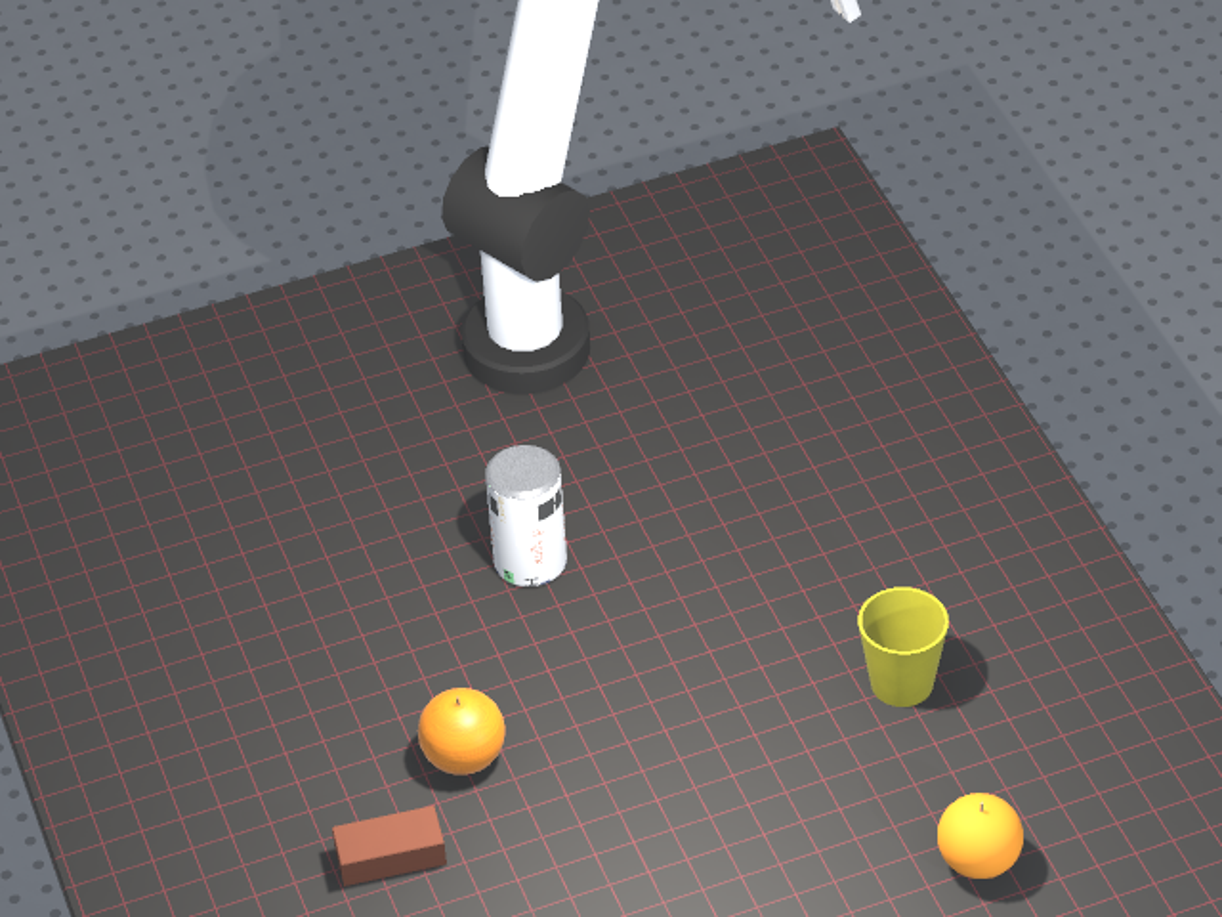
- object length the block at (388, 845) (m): 0.09
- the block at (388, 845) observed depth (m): 3.07
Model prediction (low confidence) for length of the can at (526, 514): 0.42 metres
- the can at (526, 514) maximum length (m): 0.13
